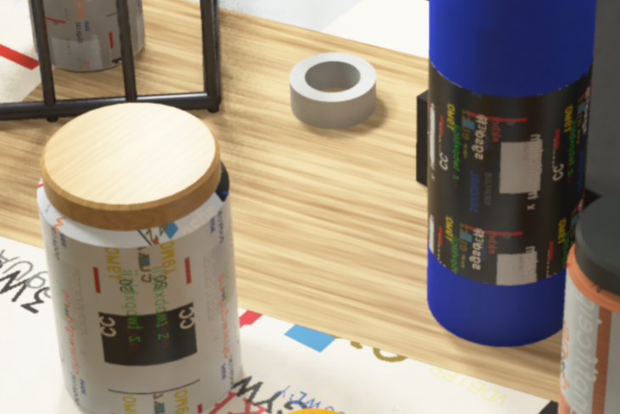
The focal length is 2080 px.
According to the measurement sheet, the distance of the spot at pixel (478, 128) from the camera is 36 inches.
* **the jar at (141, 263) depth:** 35 inches
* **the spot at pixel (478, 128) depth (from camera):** 36 inches
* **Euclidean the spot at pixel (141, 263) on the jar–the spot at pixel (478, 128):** 6 inches
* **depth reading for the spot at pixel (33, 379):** 39 inches
